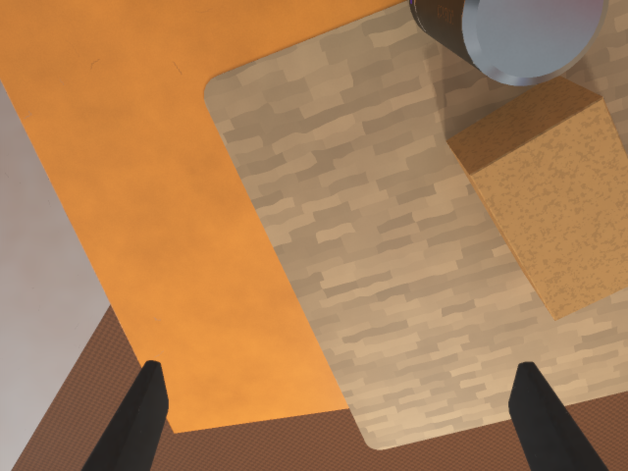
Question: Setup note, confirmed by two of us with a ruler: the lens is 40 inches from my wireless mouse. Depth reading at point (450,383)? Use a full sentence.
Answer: Point (450,383) sits 17.8 inches from the camera.

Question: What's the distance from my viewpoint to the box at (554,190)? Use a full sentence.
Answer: The range from the camera to the box at (554,190) is 11.6 inches.

